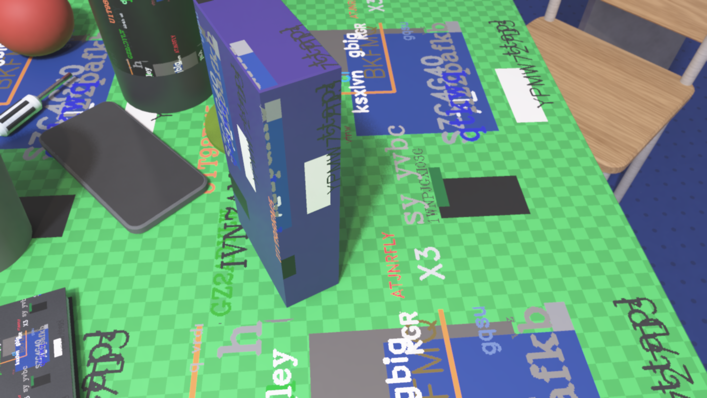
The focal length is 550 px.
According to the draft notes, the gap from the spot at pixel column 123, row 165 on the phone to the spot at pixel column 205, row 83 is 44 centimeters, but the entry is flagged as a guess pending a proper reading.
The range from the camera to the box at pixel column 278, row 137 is 25 centimeters.
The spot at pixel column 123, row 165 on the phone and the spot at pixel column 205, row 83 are 10.8 centimeters apart.
